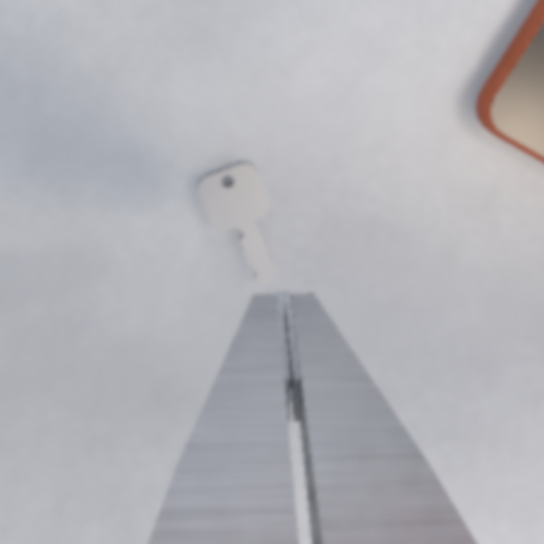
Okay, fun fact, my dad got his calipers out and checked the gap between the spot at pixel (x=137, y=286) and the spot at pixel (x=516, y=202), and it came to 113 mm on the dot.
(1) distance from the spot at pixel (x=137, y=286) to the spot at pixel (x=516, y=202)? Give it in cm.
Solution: 11.3 cm
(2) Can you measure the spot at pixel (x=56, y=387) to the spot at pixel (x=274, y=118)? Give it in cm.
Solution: 10.2 cm
